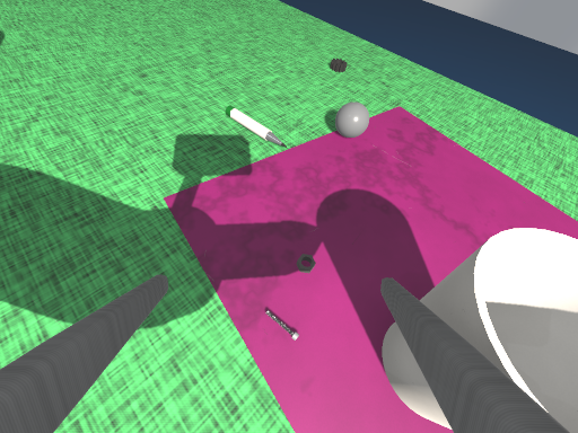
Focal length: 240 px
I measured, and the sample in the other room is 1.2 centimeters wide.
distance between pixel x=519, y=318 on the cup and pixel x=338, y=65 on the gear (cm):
41.4
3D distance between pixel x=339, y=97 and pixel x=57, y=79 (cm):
37.6
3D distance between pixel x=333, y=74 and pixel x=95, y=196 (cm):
38.1
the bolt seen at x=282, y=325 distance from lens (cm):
16.3
